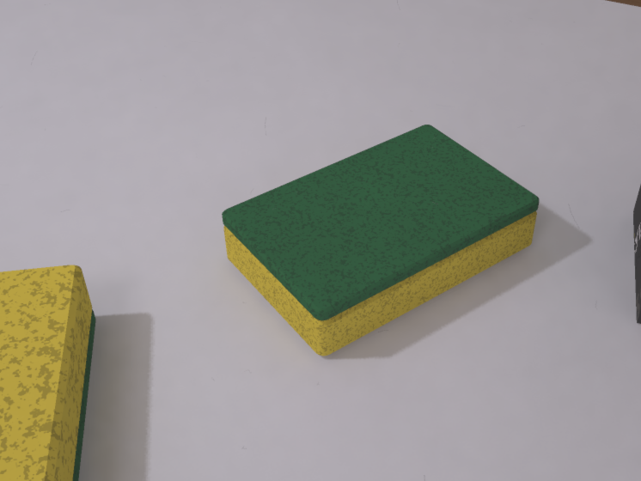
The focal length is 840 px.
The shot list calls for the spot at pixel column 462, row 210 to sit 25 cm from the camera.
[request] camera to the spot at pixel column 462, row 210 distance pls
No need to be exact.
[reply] 33 cm
